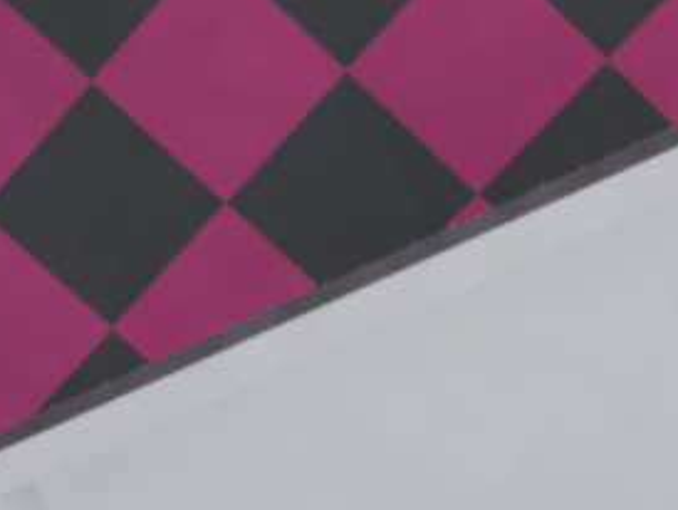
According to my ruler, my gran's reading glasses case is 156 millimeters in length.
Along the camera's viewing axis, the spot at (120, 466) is 139 millimeters out.
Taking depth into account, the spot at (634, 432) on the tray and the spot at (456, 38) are 60 millimeters apart.
